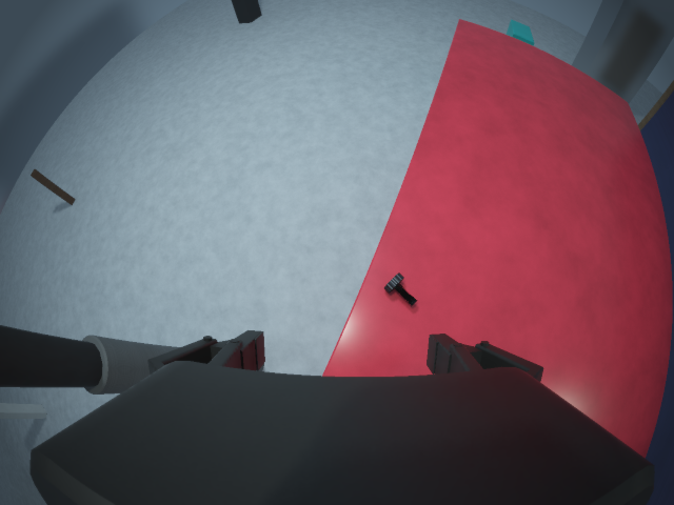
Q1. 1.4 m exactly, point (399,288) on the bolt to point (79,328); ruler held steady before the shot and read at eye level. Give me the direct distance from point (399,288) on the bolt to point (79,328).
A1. 1.4 m

